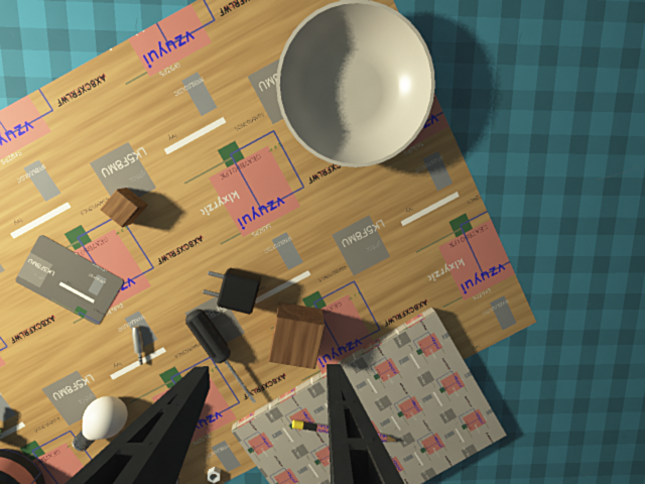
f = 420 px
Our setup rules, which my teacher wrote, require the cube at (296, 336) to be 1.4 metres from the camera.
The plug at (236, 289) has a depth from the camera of 0.39 metres.
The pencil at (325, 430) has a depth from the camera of 0.43 metres.
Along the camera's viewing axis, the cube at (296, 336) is 0.38 metres out.
